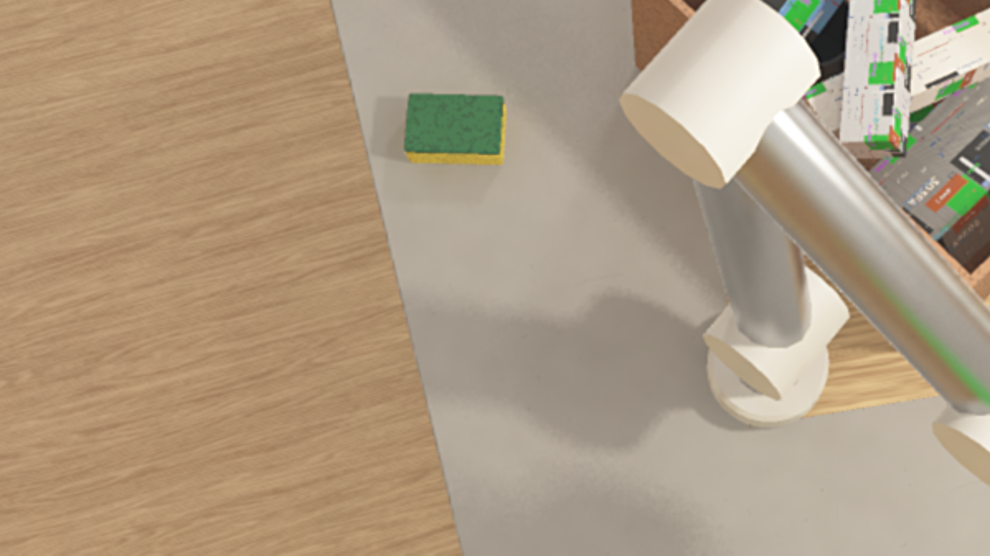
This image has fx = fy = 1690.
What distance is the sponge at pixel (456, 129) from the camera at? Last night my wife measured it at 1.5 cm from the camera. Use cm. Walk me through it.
1.5 cm can't be right, so I'll go by the picture.
Physical size ~ 6.2 cm
Edge pixels: (454, 162), (456, 94)
Apparent size = sqrt((456 - 454)**2 + (162 - 94)**2) = 68 px
Depth = focal length * physical size / apparent size = 1690 * 6.2 / 68 = 154.1 cm
